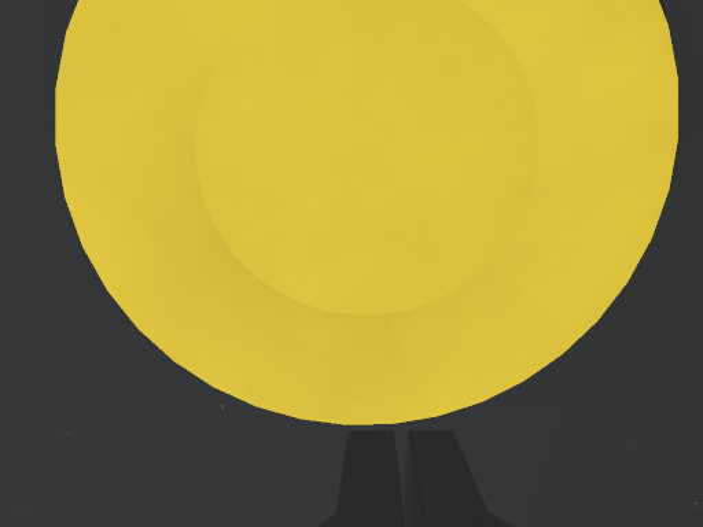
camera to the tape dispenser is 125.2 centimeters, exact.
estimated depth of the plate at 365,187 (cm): 30
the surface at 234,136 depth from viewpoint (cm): 29.1
